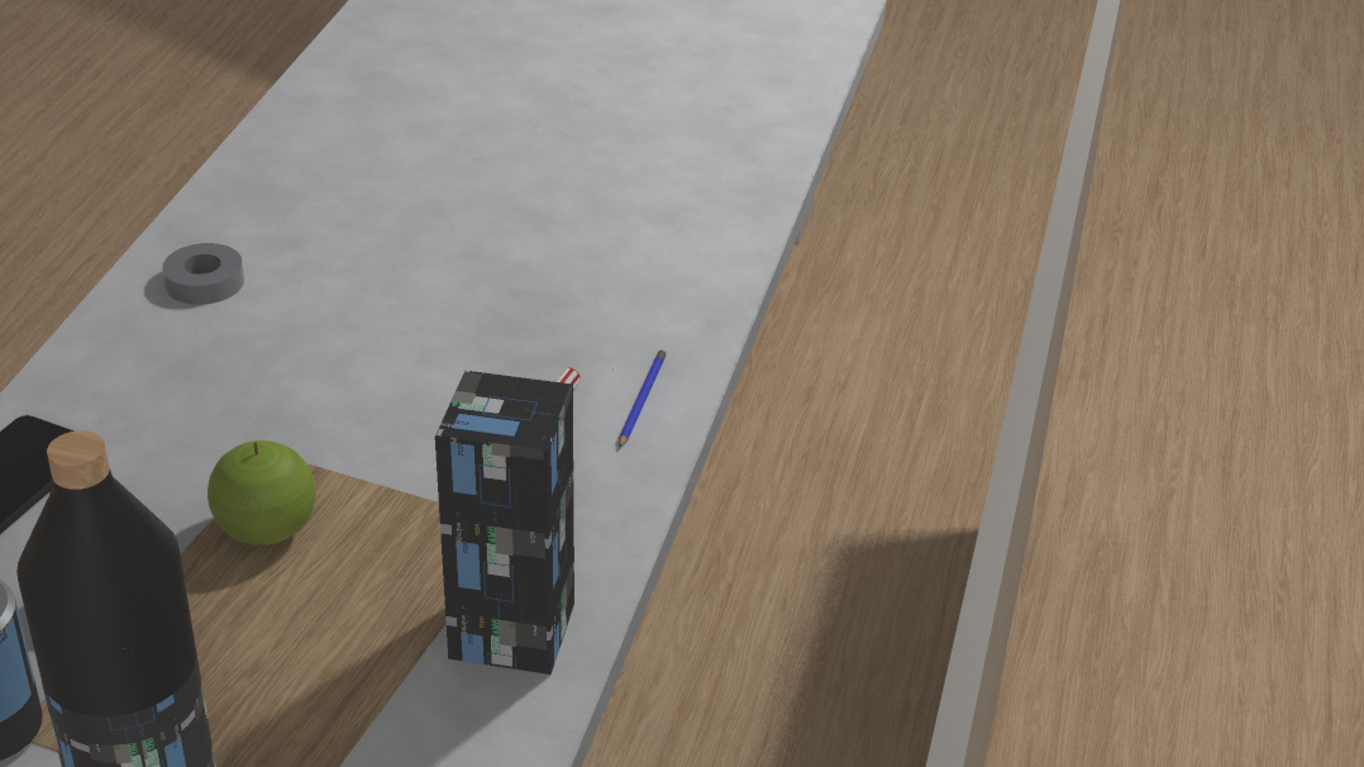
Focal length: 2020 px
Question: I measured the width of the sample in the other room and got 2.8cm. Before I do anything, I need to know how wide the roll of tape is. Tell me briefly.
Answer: The roll of tape has a width of 6.6cm.

